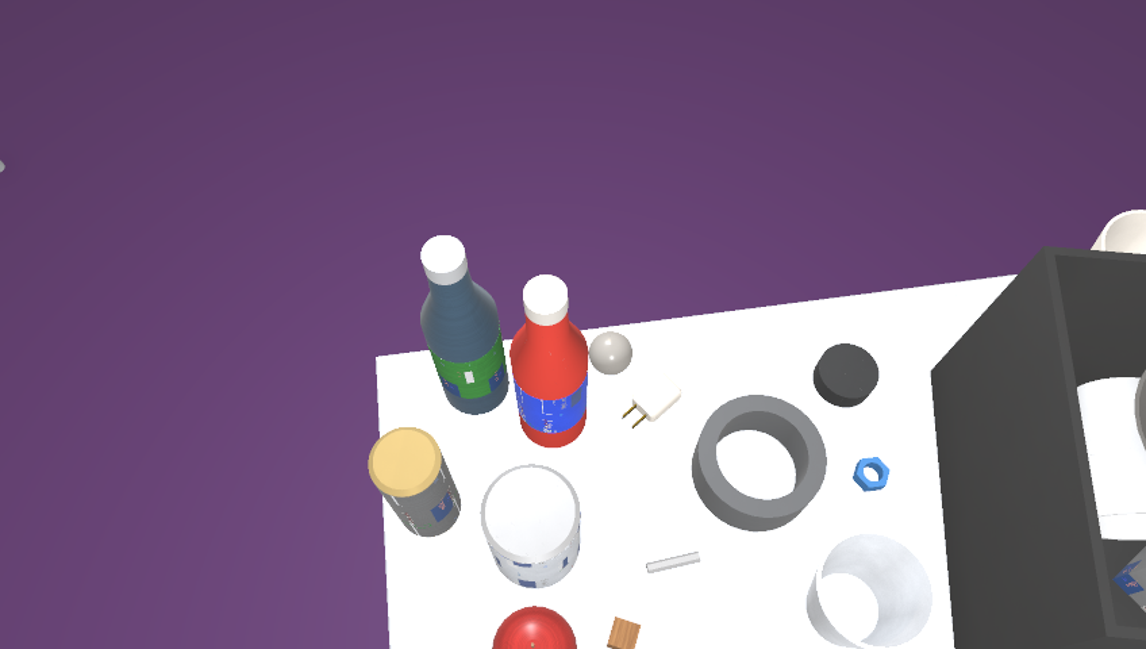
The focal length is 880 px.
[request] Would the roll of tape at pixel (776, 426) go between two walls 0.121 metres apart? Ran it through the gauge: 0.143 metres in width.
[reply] No
